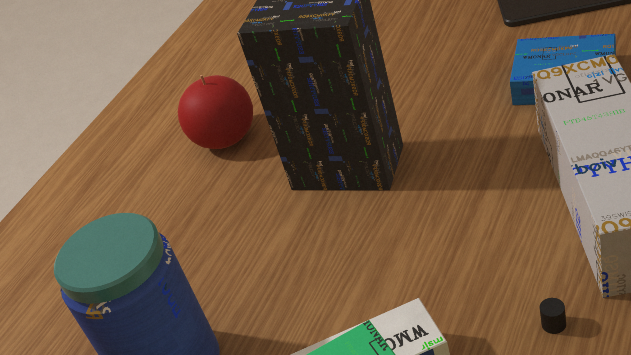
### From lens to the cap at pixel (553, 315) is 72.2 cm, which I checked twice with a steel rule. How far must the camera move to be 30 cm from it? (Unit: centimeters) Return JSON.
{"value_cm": 42.2}

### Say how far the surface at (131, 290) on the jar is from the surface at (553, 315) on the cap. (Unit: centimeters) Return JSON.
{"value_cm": 34.8}

